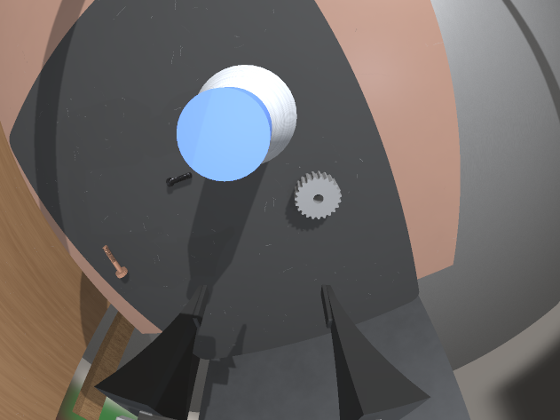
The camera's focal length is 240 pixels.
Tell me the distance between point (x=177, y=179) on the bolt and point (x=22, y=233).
515 mm
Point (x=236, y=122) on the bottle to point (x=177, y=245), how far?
247 mm
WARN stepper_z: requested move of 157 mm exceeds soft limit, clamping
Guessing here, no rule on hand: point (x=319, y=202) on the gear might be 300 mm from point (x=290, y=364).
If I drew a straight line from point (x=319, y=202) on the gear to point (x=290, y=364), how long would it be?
478 mm
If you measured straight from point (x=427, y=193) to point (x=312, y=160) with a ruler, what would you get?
139 mm
